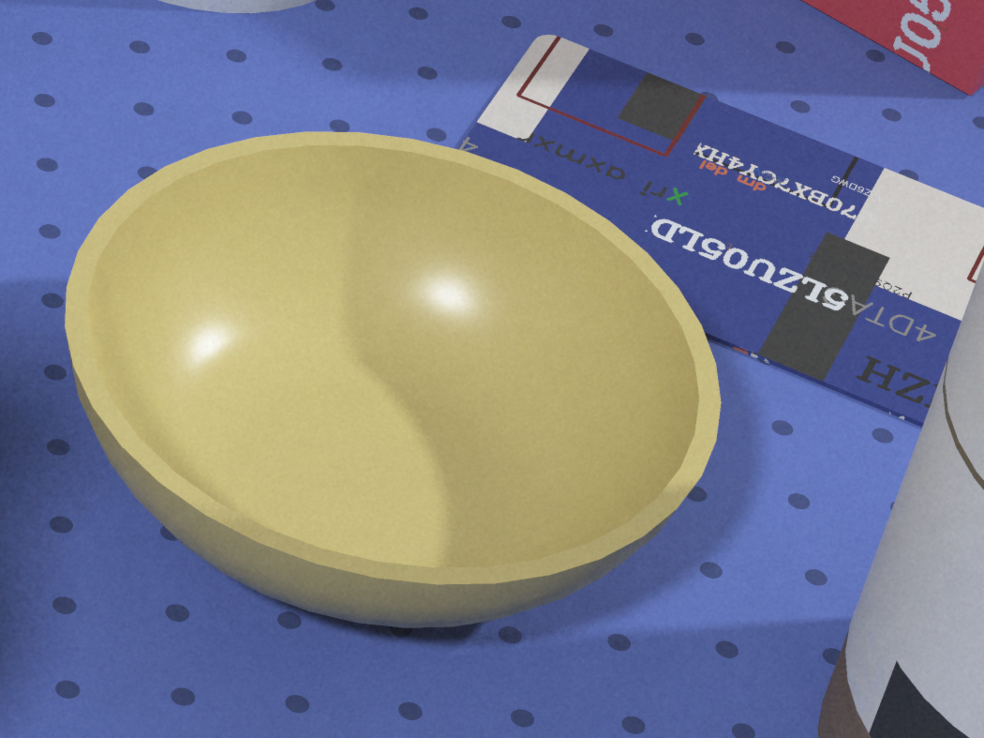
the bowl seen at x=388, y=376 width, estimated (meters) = 0.088
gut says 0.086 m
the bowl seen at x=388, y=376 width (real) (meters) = 0.088
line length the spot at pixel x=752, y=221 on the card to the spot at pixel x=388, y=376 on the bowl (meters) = 0.076
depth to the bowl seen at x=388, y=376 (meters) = 0.587
